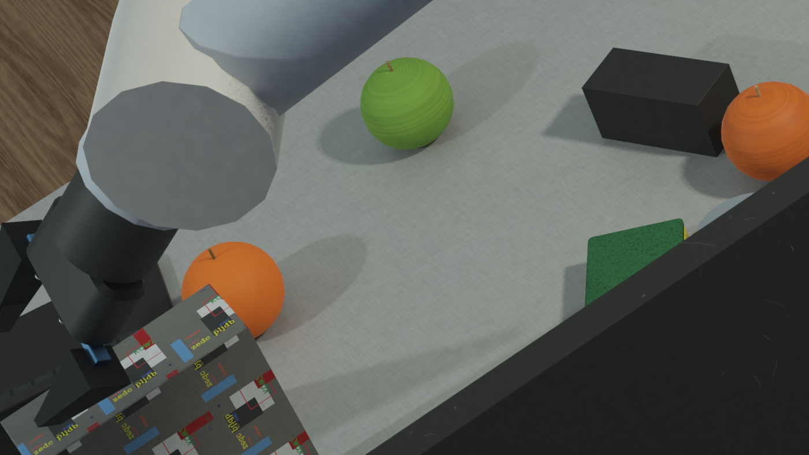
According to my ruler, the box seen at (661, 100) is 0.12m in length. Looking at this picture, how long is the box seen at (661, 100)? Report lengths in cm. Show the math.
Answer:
True span = 12.0 cm (as stated)
No estimate is needed, so the answer is 12.0 cm.
